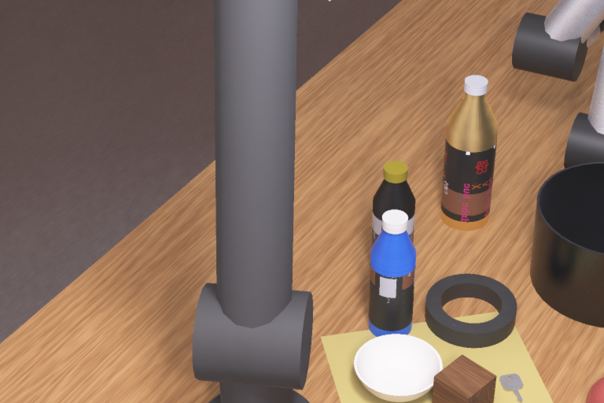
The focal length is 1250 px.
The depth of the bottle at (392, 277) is 147.1 centimetres.
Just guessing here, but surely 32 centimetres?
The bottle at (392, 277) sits 147.1 centimetres from the camera.
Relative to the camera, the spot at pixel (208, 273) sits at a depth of 163.6 centimetres.
